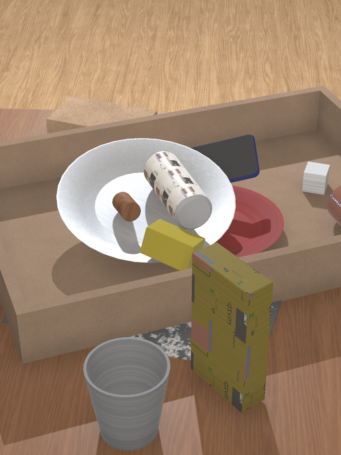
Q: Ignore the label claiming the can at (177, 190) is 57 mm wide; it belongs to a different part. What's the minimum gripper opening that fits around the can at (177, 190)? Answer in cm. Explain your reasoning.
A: Distance from the camera ≈ 127.7 cm
Endpoints: (161, 202), (192, 178)
Span in the image = √((192 - 161)² + (202 - 178)²) = 39 px
Focal length ≈ 950 px
True span = distance from the camera · span in the image / focal length = 127.7 · 39 / 950 = 5.2 cm
